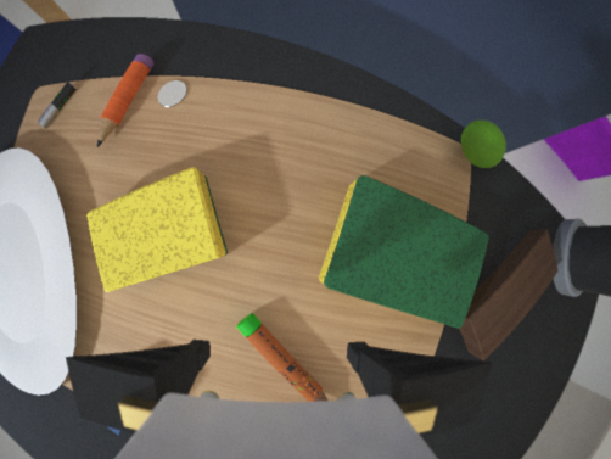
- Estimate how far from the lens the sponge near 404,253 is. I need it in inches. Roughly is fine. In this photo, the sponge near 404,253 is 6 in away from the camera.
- 6 in
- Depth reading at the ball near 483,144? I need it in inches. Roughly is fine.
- 6 in
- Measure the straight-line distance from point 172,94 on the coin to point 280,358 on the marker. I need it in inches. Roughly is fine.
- 8 in
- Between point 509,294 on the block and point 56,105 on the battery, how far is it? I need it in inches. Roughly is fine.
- 16 in
